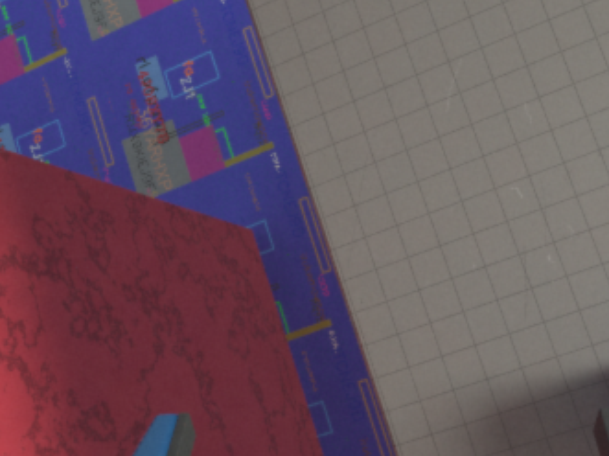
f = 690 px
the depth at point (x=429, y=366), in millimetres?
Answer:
289
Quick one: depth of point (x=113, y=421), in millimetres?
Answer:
684
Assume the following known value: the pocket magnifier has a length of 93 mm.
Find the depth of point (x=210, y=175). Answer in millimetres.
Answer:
1316
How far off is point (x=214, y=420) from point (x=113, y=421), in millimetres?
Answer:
208
